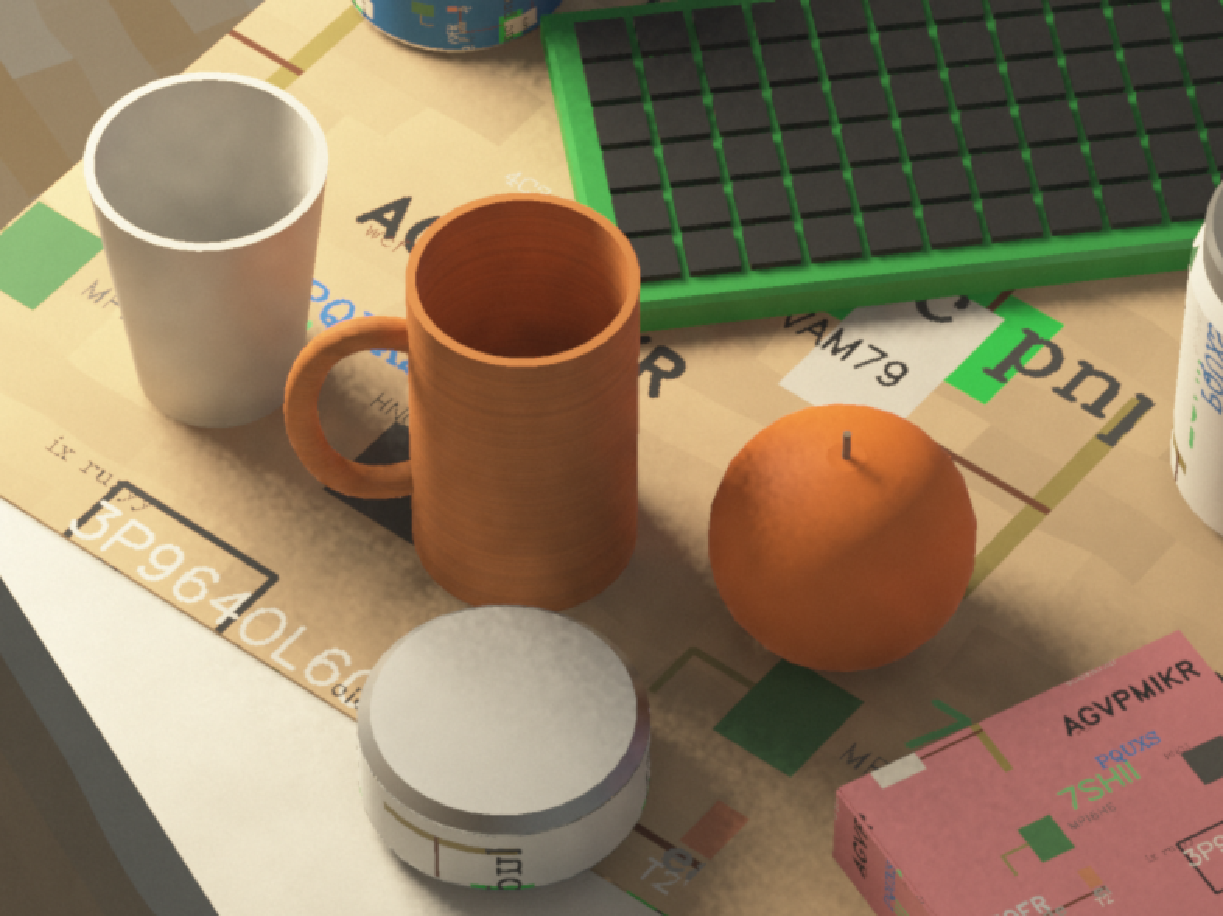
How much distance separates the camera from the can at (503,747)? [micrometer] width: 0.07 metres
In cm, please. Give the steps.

Actual span = 7.0 cm (your figure)
Edges: (358, 748), (649, 748)
Apparent span = 649 - 358 = 291 px
Focal length: about 6670 px
Depth = focal length * actual span / apparent span = 6670 * 7.0 / 291 = 160.4 cm
